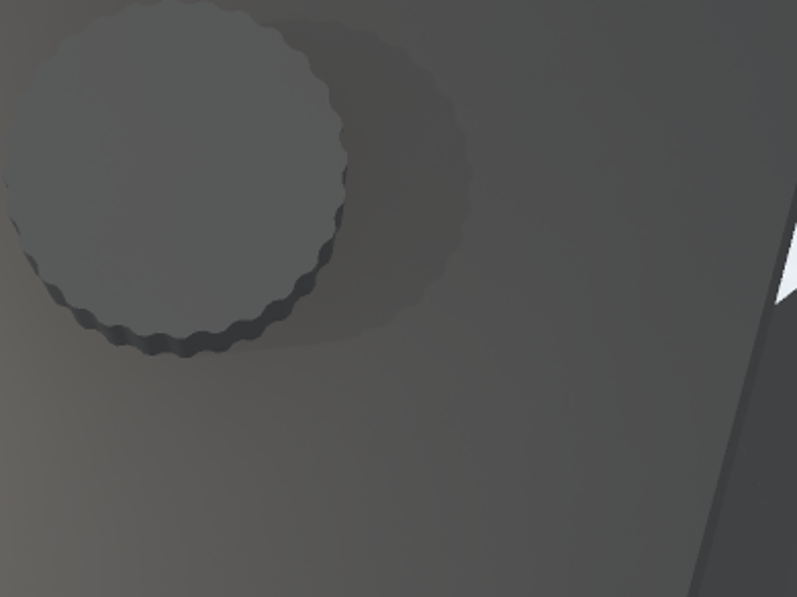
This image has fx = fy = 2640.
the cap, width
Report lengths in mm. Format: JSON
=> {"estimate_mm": 54}
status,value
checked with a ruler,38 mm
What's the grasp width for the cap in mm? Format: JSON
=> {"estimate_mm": 38}
